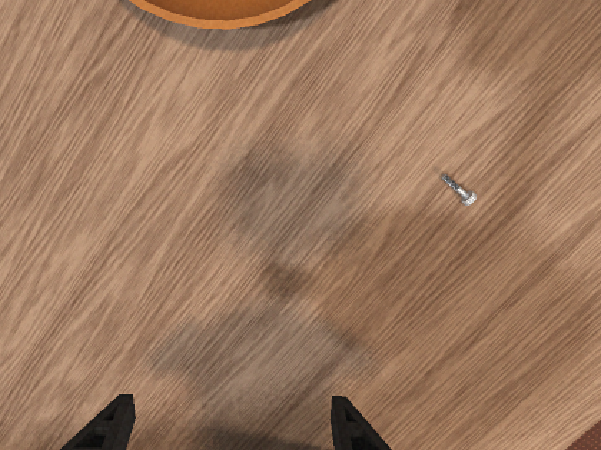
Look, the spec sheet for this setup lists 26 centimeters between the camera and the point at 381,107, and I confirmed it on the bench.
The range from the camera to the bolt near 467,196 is 27.2 centimeters.
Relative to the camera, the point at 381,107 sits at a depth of 26 centimeters.
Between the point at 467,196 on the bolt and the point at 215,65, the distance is 13.4 centimeters.
